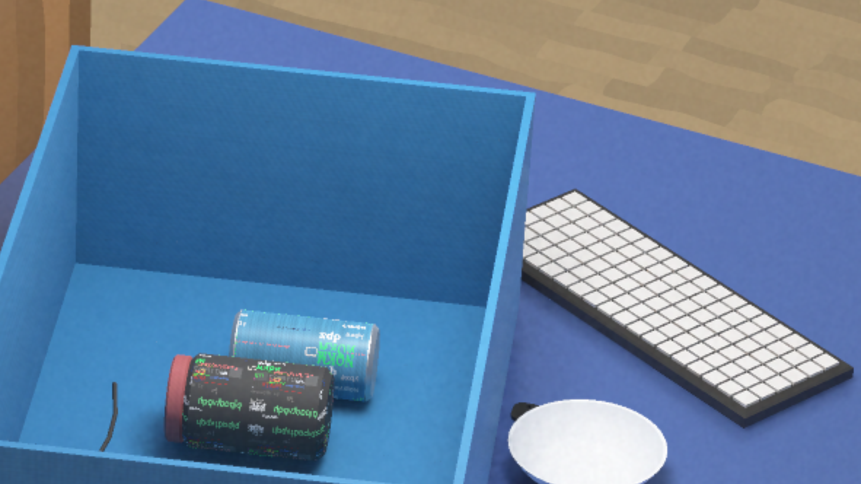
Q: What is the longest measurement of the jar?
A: roughly 0.14 m
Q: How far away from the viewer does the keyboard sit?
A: roughly 4.24 m
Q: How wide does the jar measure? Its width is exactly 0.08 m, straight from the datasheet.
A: 0.08 m
